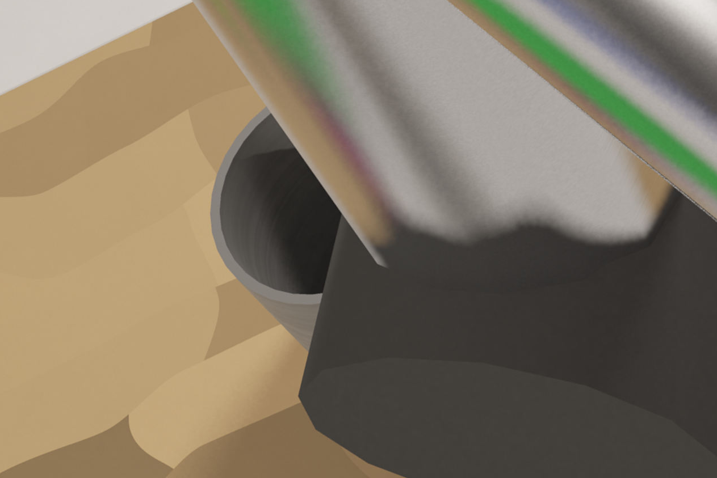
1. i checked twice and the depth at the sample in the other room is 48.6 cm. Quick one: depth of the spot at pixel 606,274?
51.4 cm
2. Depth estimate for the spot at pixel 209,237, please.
78.9 cm
